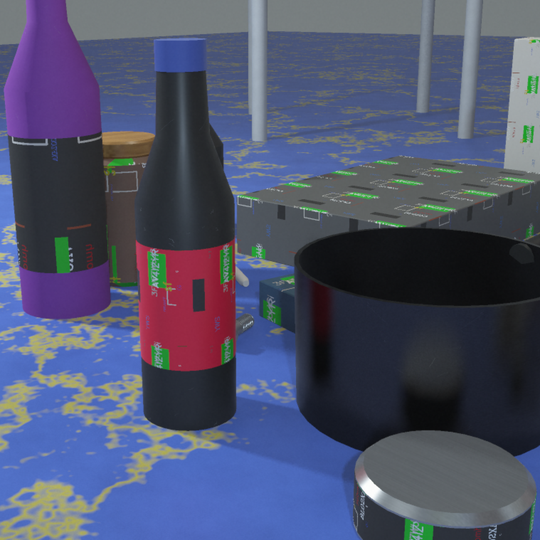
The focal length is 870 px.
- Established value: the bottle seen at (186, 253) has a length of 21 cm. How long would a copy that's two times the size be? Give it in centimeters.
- That would be 42 cm.
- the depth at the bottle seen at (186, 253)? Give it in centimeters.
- It's 45.3 cm away.
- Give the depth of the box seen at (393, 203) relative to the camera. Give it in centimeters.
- That's 76.3 cm.
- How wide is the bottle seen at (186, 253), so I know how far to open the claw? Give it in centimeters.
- 5.2 cm
